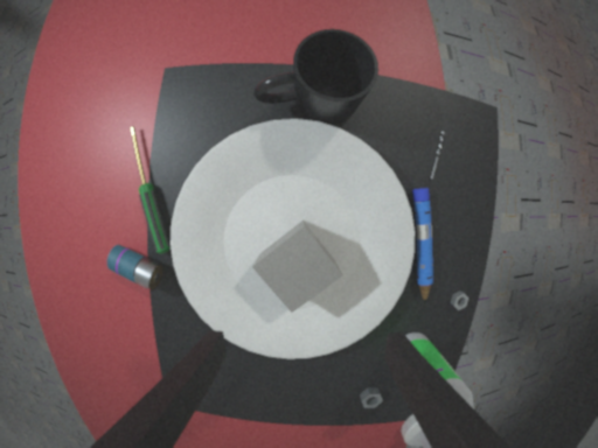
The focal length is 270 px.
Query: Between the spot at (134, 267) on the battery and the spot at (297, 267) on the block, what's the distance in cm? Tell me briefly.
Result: About 17.6 cm.
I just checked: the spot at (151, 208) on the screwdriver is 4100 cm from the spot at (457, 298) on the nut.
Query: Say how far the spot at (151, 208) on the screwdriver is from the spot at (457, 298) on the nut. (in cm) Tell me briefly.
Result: Roughly 36.1 cm. The 4100 cm figure must have the wrong number or unit.
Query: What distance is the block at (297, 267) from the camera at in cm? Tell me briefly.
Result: The block at (297, 267) sits about 22.3 cm away.
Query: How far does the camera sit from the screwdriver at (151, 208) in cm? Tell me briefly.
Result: 25.4 cm.
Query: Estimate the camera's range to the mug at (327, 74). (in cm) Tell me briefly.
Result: 25 cm, roughly.
